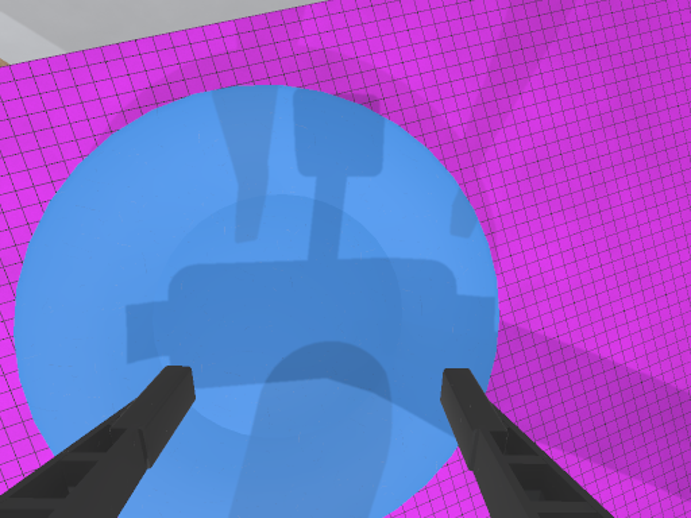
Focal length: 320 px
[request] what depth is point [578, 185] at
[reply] 206 millimetres.
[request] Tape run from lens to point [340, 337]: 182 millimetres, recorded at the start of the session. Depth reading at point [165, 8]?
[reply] 561 millimetres.
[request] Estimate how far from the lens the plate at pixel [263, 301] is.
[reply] 175 millimetres.
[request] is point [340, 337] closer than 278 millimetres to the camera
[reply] Yes.
